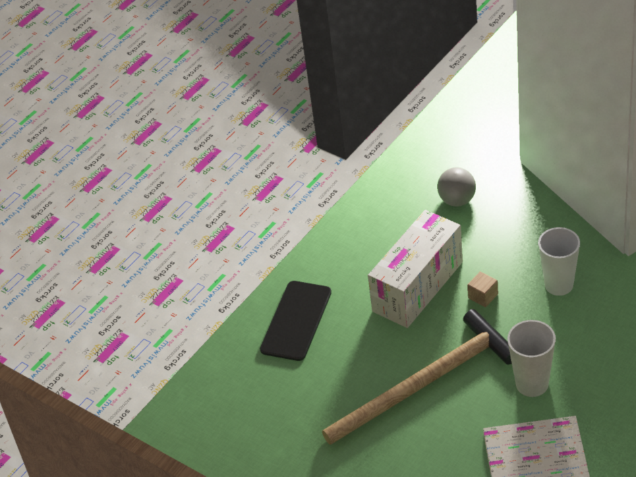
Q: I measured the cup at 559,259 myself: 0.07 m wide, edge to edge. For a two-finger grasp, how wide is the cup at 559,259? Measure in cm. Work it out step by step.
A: True size: about 7.0 cm (as stated)
There's nothing to calculate: the width is 7.0 cm.
